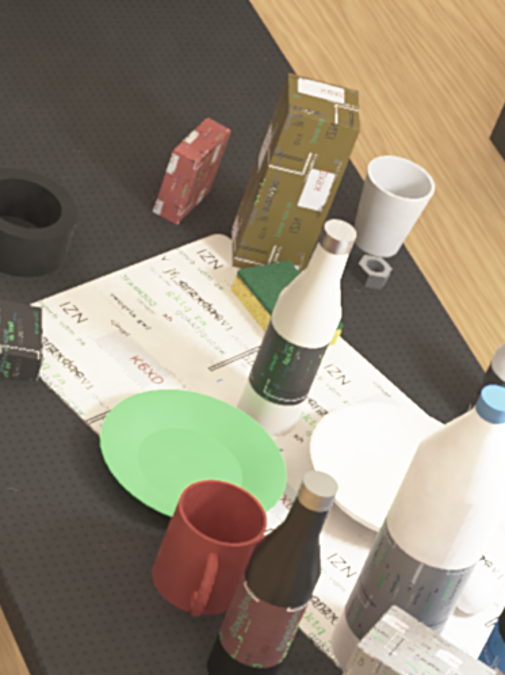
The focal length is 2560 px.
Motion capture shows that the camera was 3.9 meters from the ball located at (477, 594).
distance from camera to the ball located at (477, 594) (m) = 3.9
